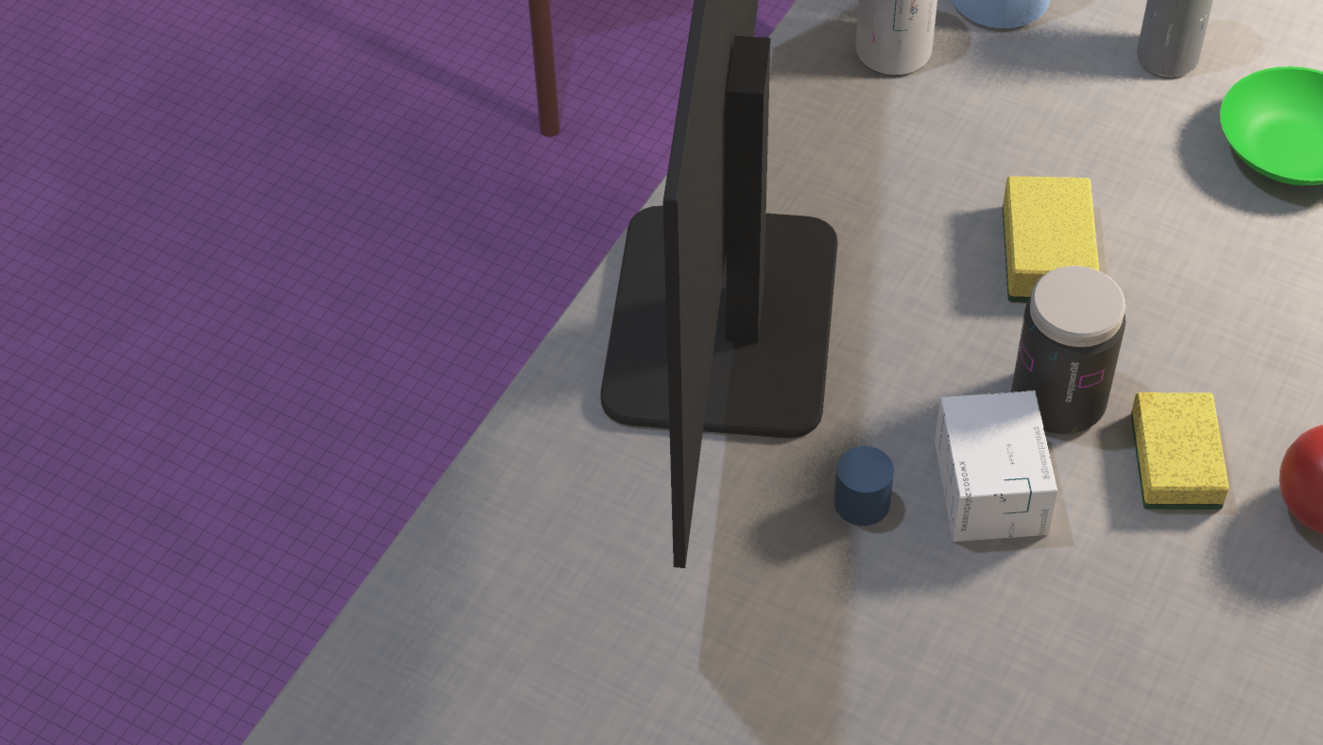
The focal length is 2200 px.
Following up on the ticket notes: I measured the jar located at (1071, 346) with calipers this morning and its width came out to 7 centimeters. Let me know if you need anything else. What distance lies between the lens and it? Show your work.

Physical size ~ 7.0 cm (your figure)
Opposite edges: (1020, 340), (1117, 359)
Size in pixels = sqrt((1117 - 1020)**2 + (359 - 340)**2) = 99 px
Distance from the camera = focal length * physical size / size in pixels = 2200 * 7.0 / 99 = 155.6 cm
